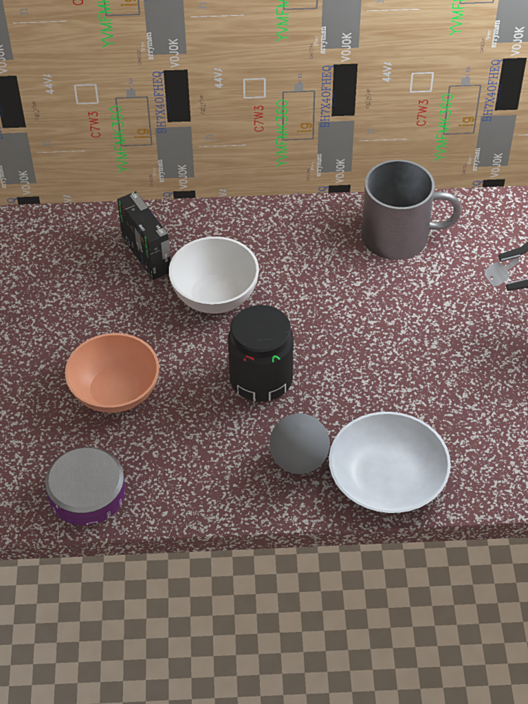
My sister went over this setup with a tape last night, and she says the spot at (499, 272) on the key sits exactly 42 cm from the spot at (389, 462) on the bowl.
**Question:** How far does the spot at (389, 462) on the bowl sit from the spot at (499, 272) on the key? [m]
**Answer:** 0.42 meters

